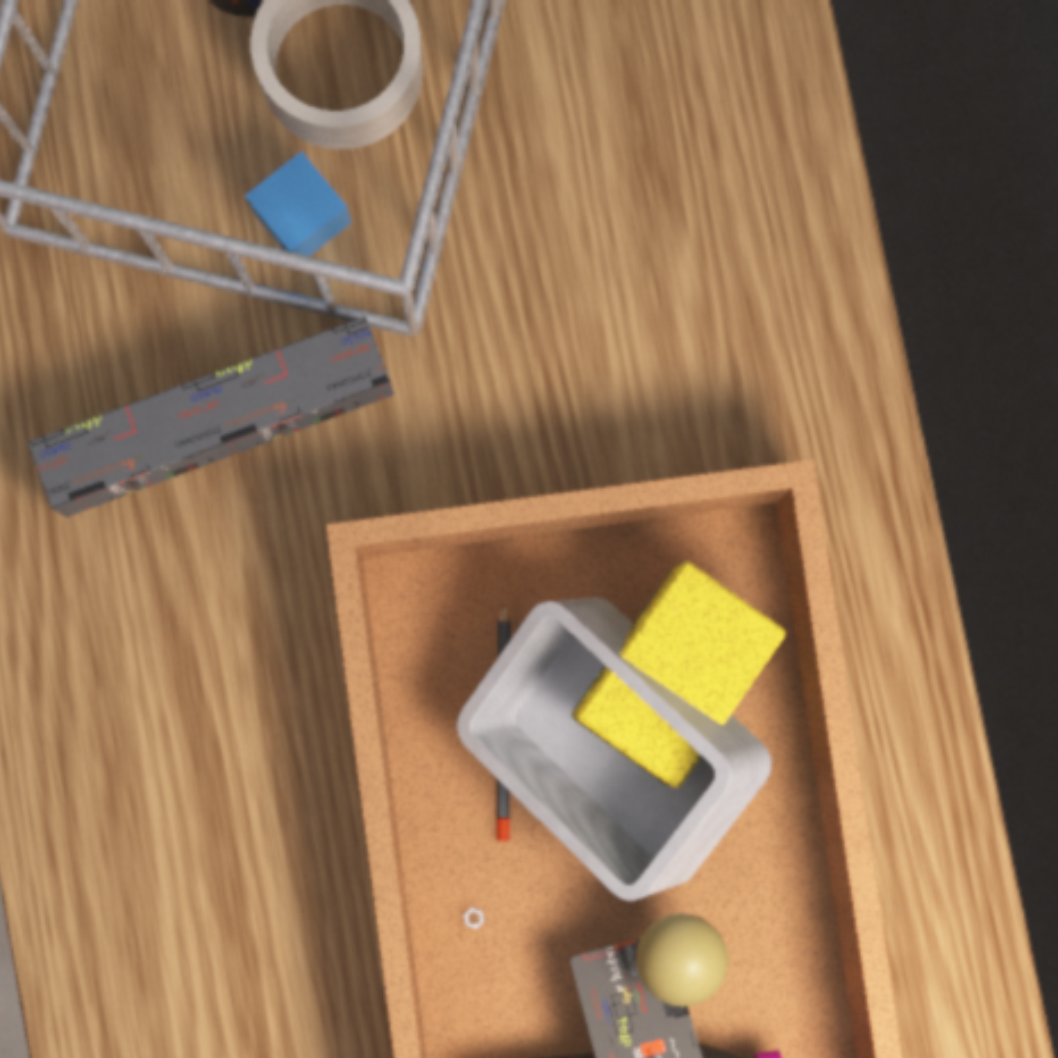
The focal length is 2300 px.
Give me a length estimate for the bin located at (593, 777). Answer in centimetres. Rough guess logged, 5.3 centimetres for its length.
14.9 centimetres.
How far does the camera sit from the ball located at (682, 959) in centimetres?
117.4 centimetres.
